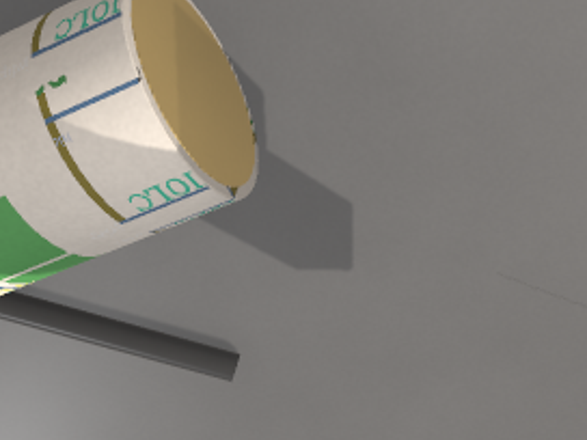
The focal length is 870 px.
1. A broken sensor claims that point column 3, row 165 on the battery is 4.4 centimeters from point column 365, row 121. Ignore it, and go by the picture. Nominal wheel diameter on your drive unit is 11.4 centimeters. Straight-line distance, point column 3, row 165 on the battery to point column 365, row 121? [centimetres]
roughly 5.4 centimeters
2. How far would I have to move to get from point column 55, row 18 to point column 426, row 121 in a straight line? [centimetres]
roughly 5.6 centimeters
